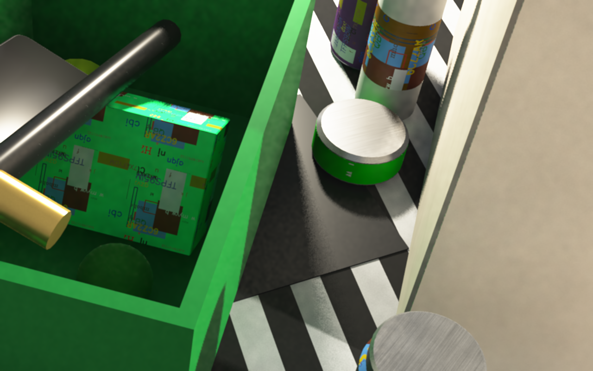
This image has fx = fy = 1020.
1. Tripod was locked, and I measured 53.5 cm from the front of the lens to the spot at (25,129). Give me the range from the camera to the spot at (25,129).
53.5 cm
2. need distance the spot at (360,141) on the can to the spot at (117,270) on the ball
approximately 21.9 cm
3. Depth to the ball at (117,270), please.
approximately 60 cm
